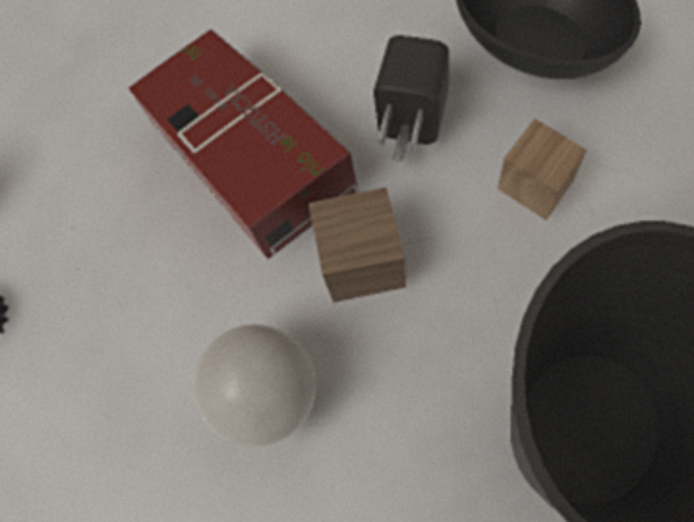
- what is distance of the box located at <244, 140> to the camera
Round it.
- 23 cm
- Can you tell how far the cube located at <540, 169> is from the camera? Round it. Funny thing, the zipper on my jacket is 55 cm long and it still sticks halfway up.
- 22 cm
